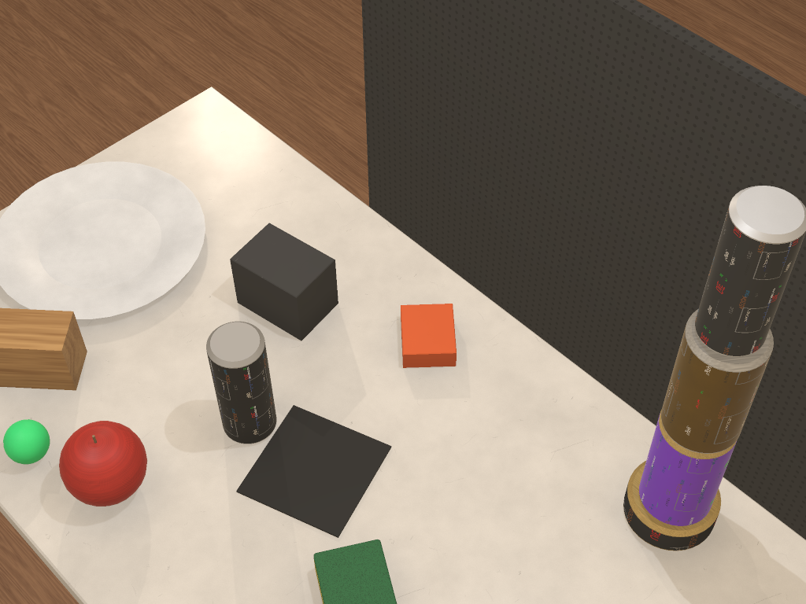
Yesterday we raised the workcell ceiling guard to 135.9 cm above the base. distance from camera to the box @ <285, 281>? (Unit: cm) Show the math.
Actual size ≈ 11.6 cm
Edges: (238, 252), (332, 308)
Size in the image = √((332 − 238)² + (308 − 252)²) = 109 px
Focal length ≈ 1210 px
Depth = focal length × actual size / size in the image = 1210 × 11.6 / 109 = 128.8 cm
